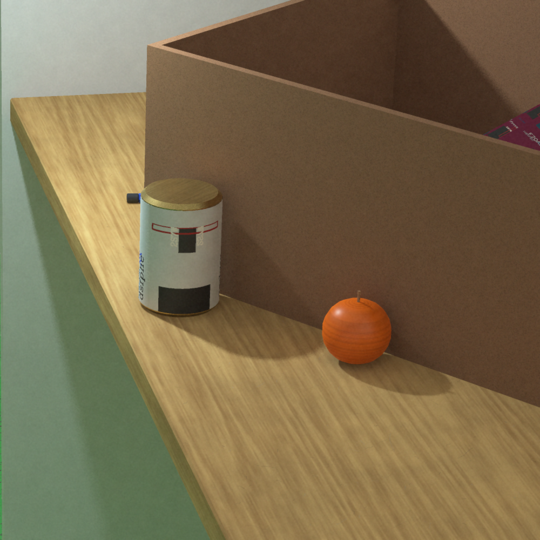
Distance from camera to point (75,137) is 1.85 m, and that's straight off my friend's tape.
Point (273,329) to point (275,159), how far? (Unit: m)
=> around 0.12 m
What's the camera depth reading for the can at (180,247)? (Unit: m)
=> around 1.5 m
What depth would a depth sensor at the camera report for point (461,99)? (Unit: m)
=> around 1.75 m
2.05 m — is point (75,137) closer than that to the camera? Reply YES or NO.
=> YES
